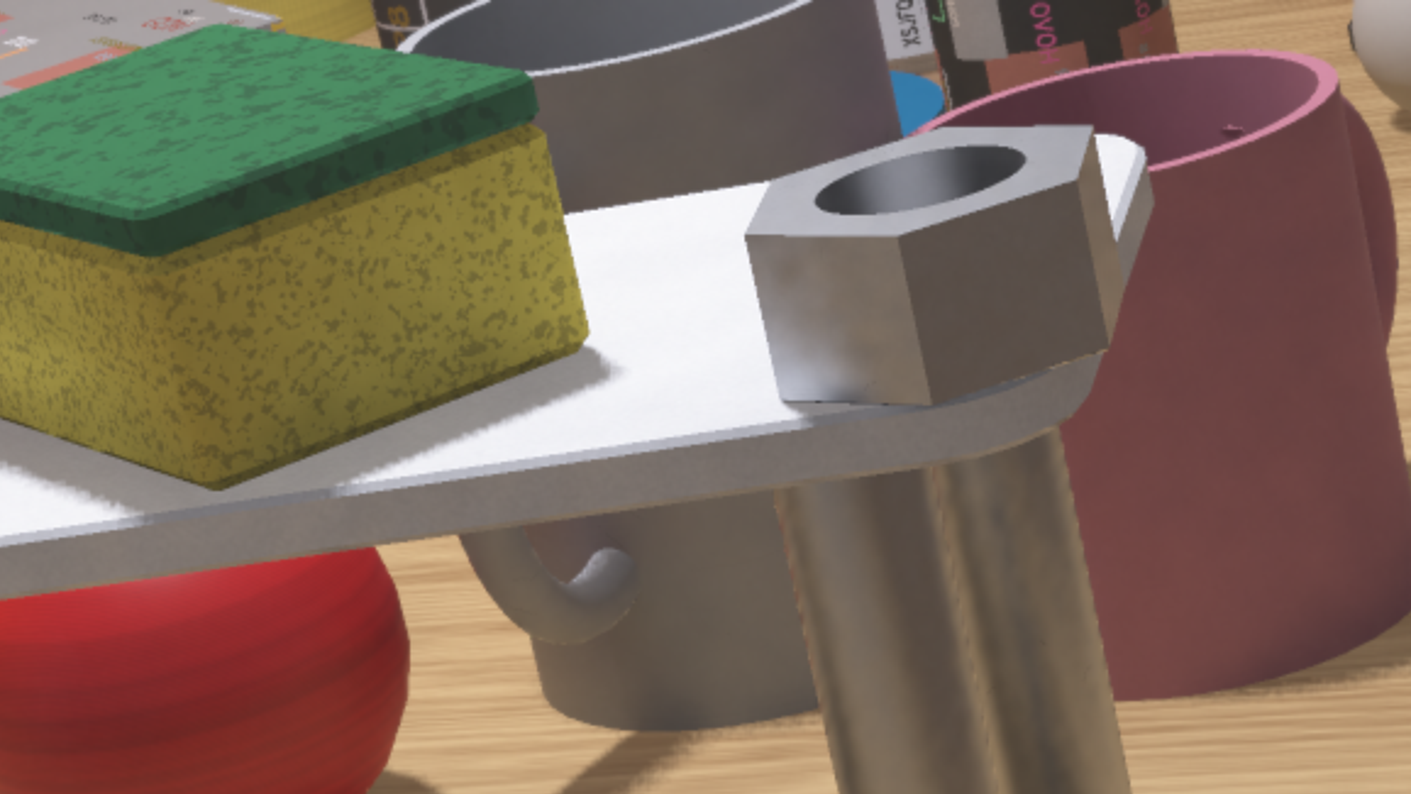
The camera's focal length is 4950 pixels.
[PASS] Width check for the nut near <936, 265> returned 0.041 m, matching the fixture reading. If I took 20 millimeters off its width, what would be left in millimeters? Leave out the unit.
21

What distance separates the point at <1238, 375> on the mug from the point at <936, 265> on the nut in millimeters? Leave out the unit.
223

